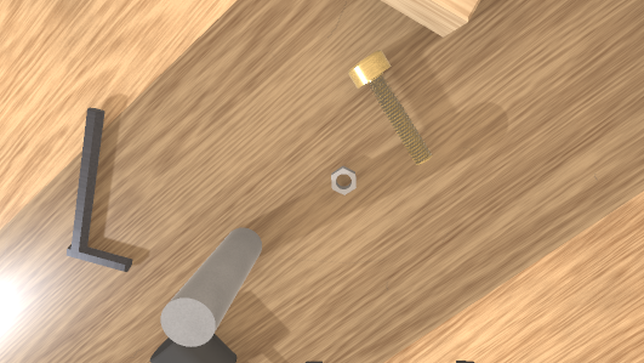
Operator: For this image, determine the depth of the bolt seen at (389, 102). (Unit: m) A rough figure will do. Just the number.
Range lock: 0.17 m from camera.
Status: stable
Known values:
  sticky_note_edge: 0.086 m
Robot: 0.17
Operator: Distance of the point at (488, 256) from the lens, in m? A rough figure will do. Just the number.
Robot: 0.2
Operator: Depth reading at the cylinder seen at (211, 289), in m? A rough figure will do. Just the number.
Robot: 0.14
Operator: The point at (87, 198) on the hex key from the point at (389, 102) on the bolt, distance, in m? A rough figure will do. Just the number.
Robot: 0.16
